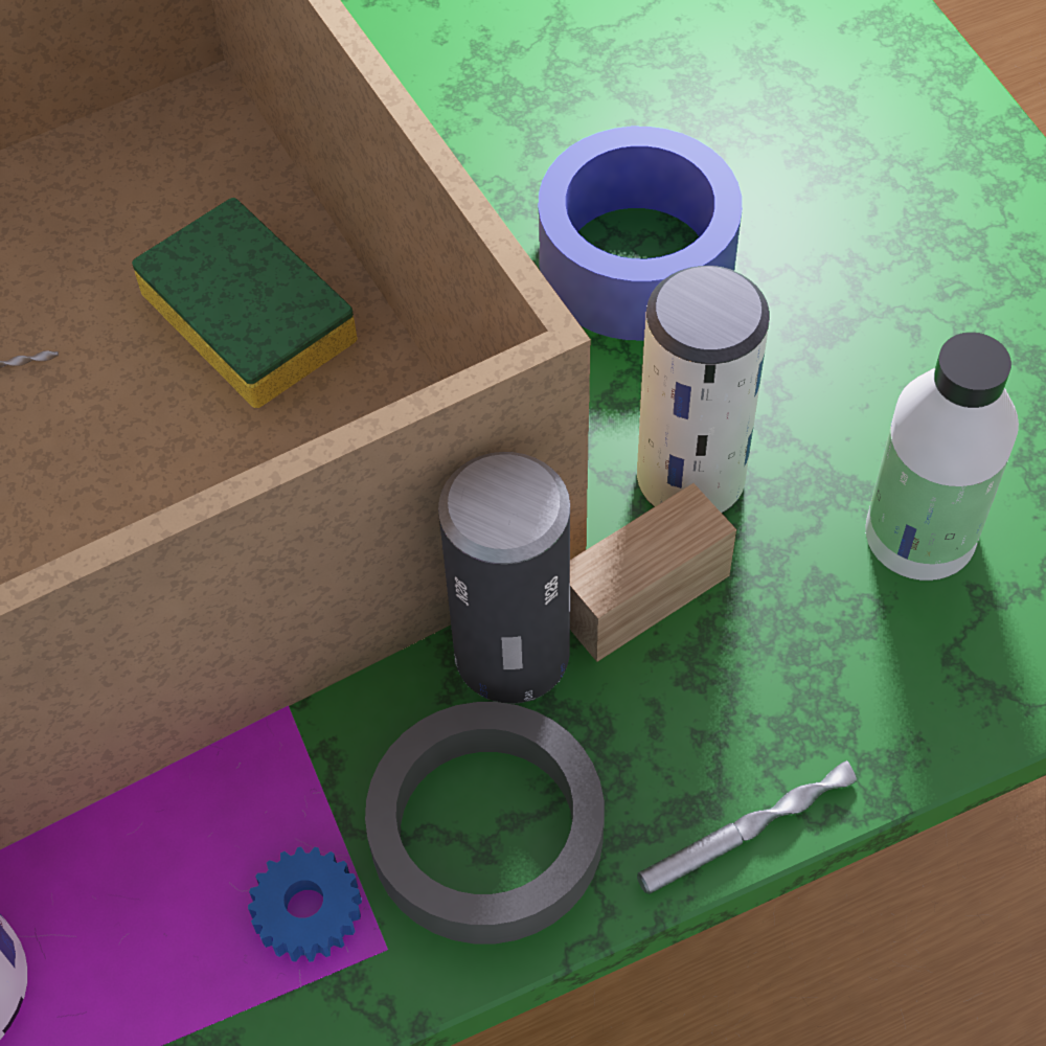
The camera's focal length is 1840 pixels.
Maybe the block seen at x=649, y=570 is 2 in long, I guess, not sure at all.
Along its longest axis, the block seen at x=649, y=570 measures 3 in.
